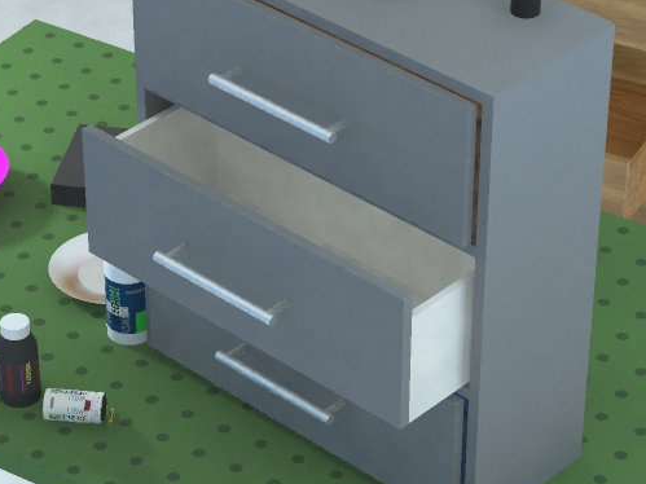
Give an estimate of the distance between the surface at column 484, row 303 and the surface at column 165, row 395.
0.48m
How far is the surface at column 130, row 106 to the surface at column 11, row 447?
0.67m
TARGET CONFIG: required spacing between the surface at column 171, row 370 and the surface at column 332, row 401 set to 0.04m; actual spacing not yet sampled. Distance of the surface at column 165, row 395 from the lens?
2.76m
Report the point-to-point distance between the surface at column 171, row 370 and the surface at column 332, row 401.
0.24m
